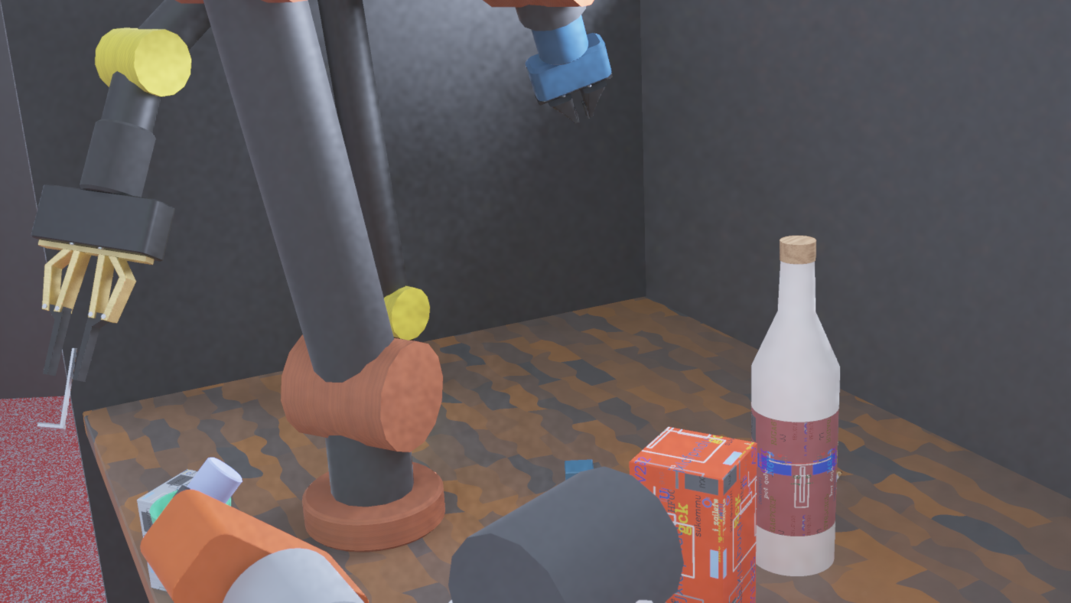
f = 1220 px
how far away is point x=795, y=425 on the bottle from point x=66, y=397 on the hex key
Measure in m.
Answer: 0.687 meters
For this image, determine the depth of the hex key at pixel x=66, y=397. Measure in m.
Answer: 1.171 meters
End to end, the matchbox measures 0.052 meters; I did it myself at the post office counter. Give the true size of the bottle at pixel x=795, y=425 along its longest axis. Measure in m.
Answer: 0.307 meters
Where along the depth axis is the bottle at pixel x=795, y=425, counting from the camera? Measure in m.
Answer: 1.045 meters
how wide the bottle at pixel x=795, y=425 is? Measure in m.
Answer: 0.074 meters
